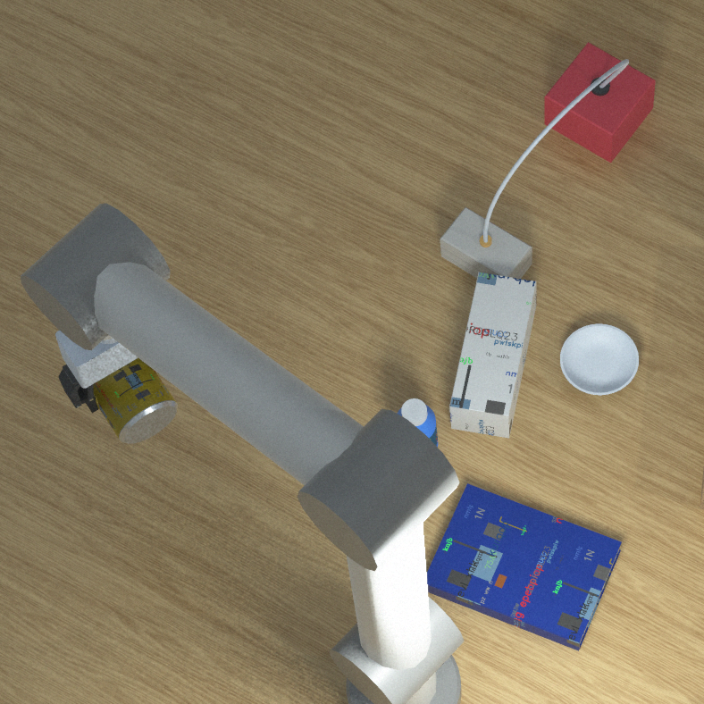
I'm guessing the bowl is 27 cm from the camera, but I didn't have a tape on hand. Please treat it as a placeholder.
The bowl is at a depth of 288 cm.
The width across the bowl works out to 10 cm.
